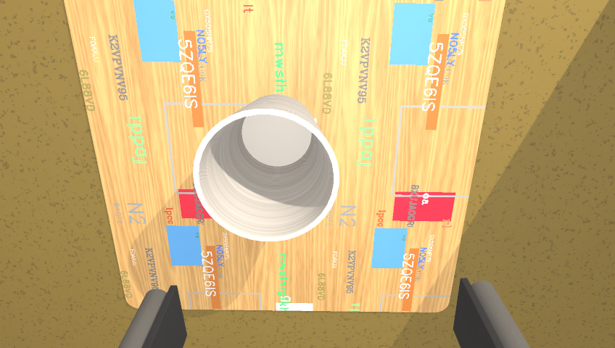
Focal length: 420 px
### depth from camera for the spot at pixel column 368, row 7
26.1 cm

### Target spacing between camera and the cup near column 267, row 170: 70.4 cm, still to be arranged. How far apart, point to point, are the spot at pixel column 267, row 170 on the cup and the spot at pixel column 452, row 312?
20.6 cm

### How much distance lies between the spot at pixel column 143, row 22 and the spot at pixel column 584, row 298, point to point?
40.1 cm

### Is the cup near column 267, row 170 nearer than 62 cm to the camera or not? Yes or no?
yes

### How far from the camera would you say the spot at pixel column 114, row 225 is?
32.5 cm

